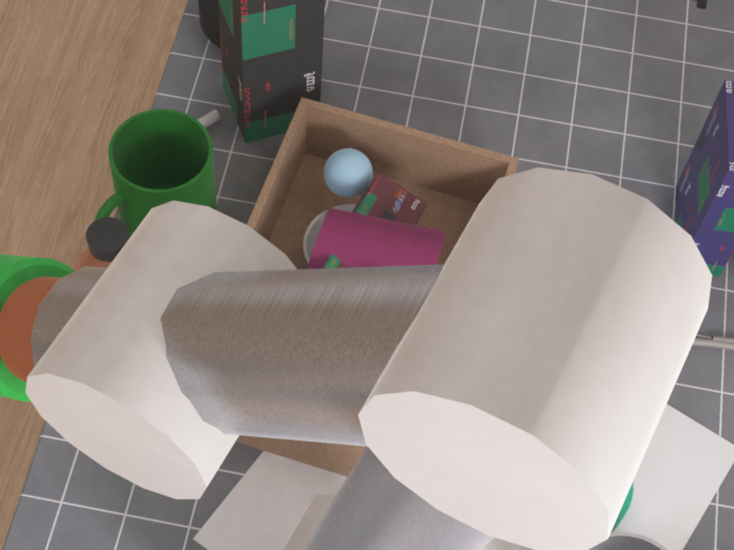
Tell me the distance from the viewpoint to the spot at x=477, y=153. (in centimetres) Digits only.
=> 114.4
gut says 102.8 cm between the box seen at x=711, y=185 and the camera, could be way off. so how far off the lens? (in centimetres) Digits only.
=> 109.7
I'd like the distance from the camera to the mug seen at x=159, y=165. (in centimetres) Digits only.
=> 116.8
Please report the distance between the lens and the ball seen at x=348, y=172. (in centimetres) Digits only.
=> 112.5
